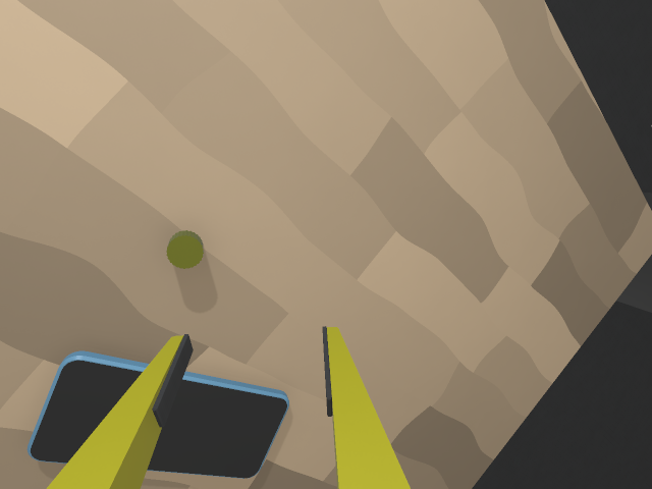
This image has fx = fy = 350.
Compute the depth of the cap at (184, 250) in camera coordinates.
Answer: 19.3 cm
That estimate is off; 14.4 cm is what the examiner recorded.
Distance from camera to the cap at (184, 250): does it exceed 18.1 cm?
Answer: No
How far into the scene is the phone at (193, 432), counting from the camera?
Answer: 16.9 cm
